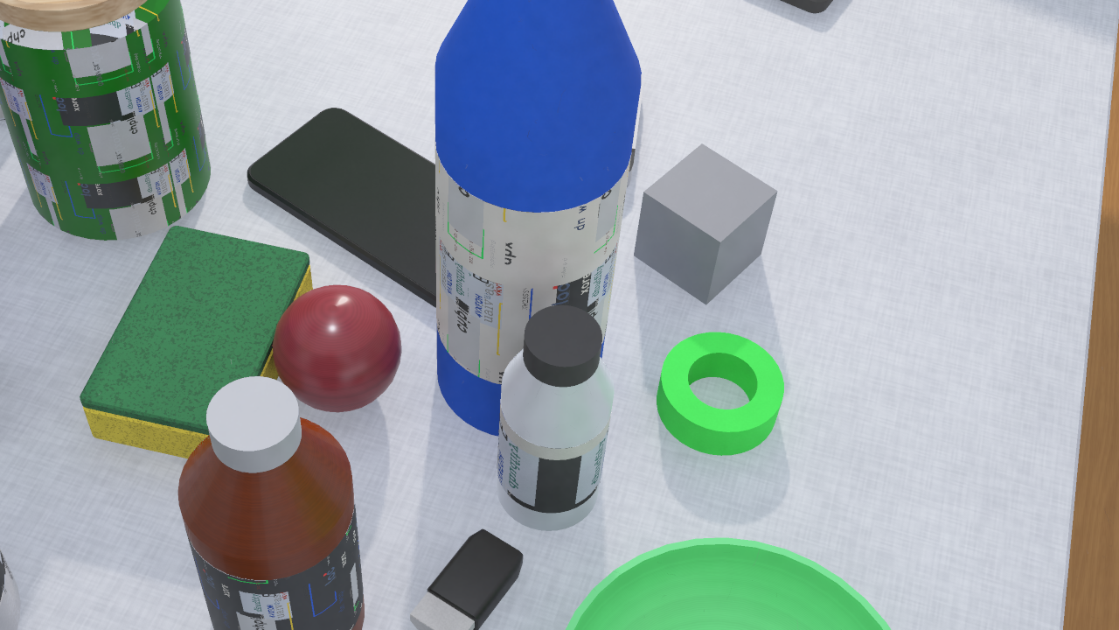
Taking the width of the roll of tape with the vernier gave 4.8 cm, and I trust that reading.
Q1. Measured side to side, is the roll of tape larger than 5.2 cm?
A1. No.

